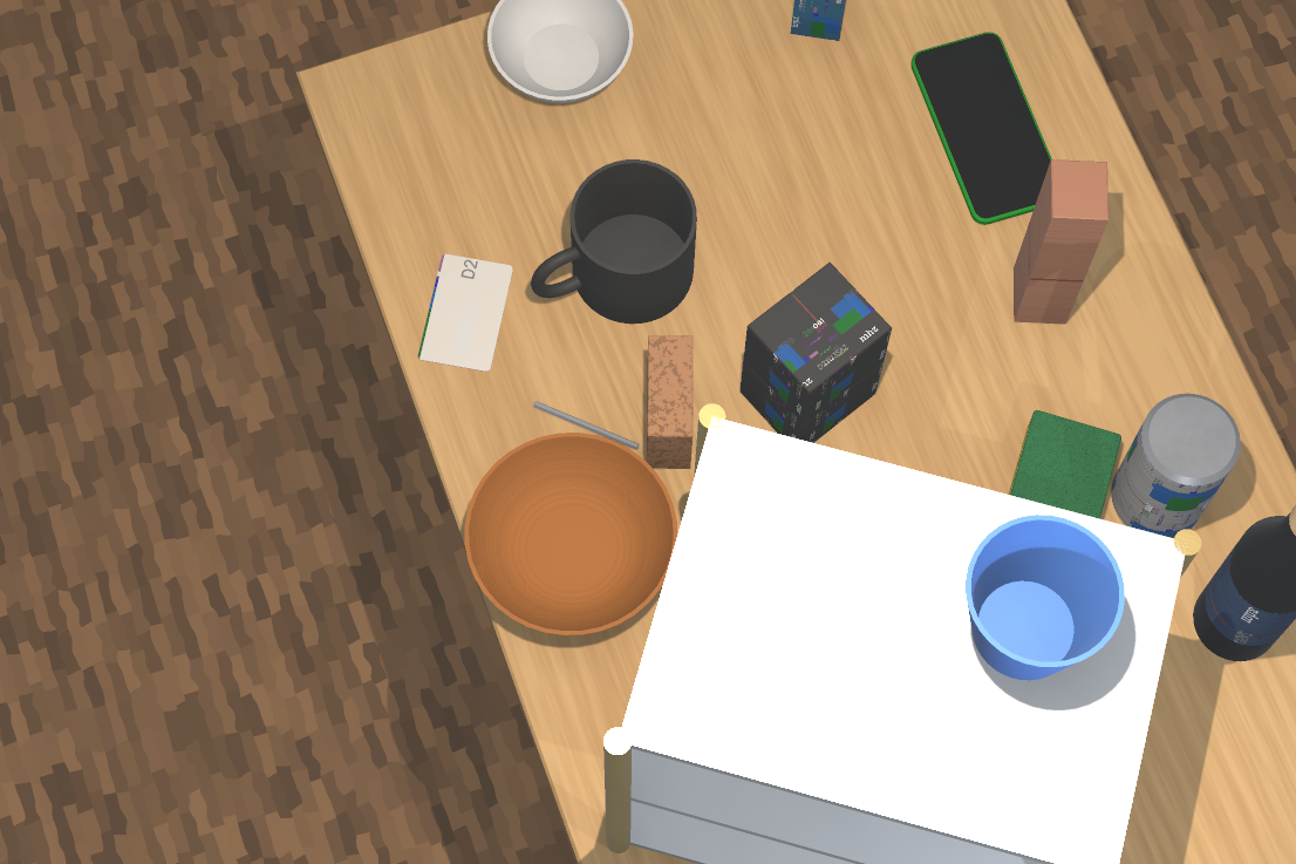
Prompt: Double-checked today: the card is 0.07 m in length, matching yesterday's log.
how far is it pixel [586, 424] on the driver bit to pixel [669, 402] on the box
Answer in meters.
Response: 0.07 m

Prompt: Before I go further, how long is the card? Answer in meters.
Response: Using the given value, 0.07 m.

